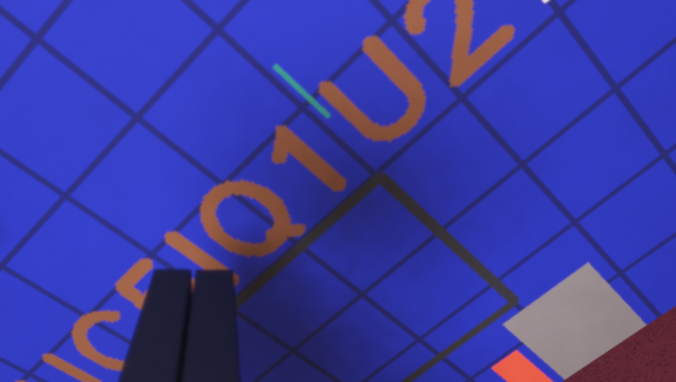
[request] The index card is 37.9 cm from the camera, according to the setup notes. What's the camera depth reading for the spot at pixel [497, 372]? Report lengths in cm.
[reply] The range from the camera to the spot at pixel [497, 372] is 26.7 cm.
